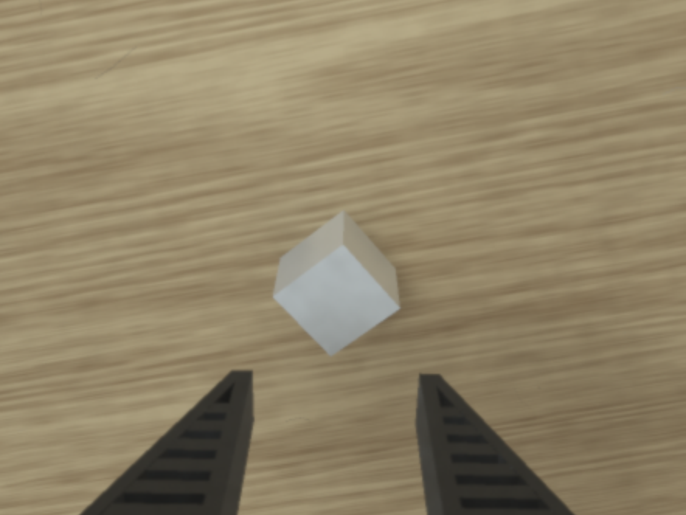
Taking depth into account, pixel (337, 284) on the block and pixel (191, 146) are 5cm apart.
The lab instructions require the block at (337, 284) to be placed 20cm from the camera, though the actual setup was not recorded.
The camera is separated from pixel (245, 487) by 25cm.
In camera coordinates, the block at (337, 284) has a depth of 19cm.
